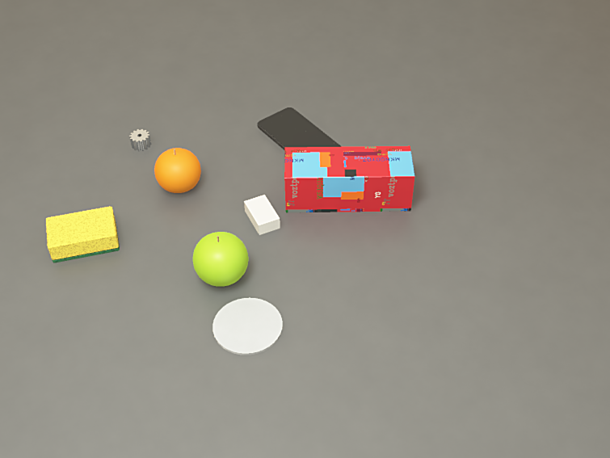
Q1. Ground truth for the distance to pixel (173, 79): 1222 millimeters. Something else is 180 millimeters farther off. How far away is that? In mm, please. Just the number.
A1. 1402

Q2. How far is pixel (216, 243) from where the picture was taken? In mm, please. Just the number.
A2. 912

